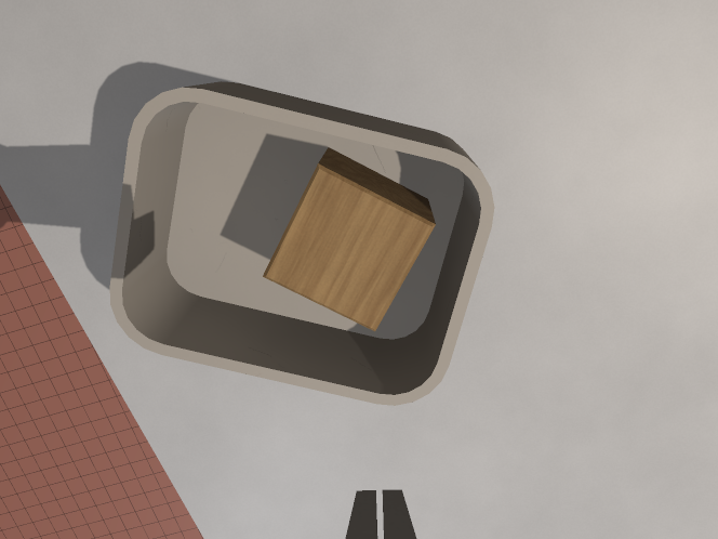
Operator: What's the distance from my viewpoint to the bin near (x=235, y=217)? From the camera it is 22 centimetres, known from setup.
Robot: 22 centimetres
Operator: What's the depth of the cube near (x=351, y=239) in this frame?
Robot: Approx. 18.3 centimetres
